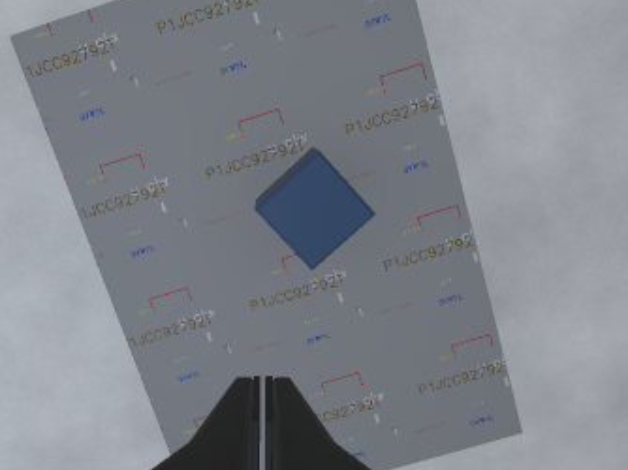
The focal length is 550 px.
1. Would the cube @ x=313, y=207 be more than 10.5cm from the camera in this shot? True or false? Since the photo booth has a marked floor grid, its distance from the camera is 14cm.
true
